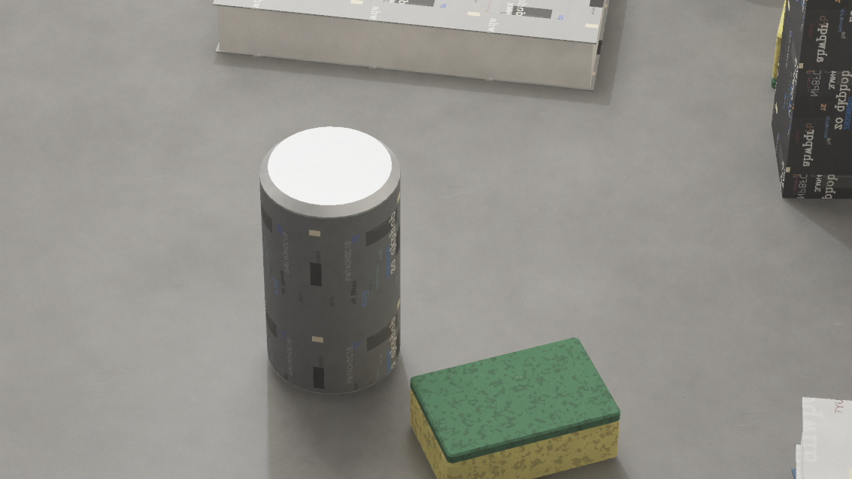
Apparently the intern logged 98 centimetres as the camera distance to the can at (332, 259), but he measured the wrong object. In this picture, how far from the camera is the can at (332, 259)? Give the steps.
Real span ≈ 6.5 cm
Opposite edges: (263, 260), (399, 260)
Apparent span = 399 - 263 = 136 px
Focal length ≈ 2560 px
Distance from the camera = focal length * real span / apparent span = 2560 * 6.5 / 136 = 122.4 cm
